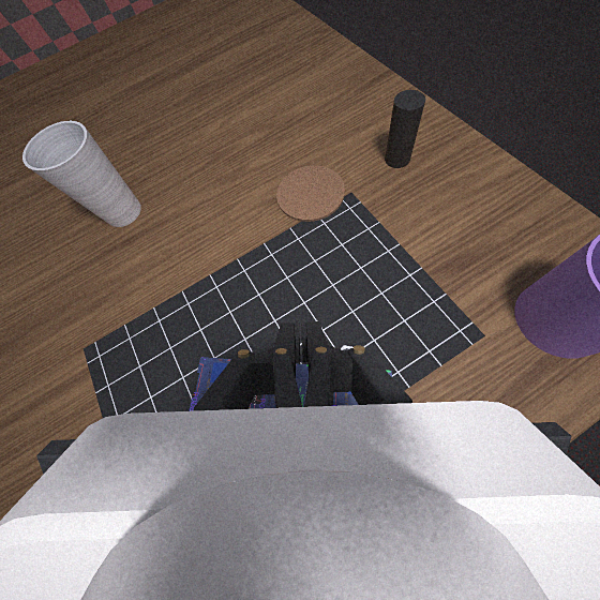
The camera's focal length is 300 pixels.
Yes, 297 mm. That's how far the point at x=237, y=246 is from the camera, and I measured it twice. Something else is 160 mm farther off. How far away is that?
457 mm

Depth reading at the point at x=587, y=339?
188 mm

